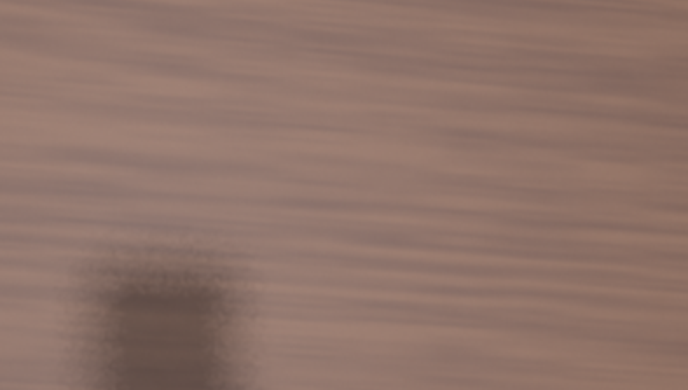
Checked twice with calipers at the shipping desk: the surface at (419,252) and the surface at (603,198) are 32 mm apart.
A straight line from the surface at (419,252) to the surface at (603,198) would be 32 mm long.
